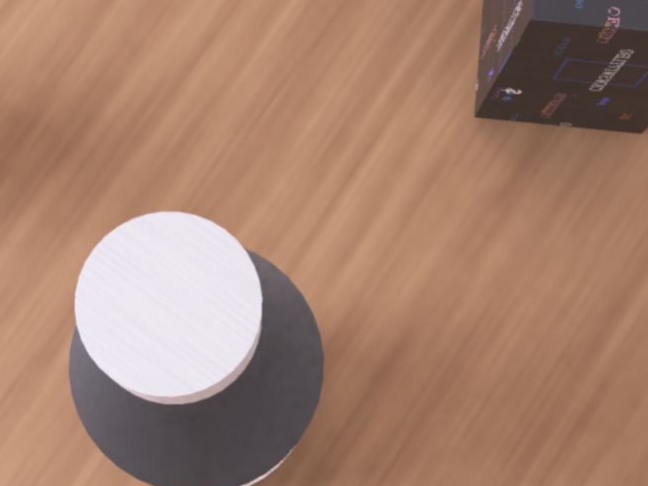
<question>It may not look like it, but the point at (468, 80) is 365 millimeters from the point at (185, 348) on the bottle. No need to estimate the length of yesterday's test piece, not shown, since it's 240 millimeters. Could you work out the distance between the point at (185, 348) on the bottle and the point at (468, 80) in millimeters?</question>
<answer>365 millimeters</answer>
